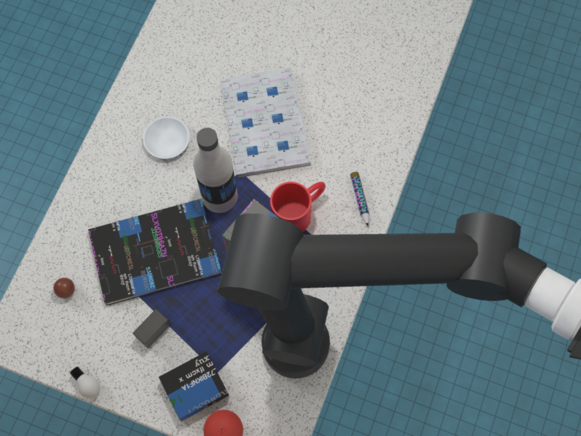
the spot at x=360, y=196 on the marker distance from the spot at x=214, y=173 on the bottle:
0.27 m
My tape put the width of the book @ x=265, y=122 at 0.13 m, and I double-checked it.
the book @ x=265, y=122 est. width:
0.13 m
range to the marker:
1.5 m
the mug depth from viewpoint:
1.51 m
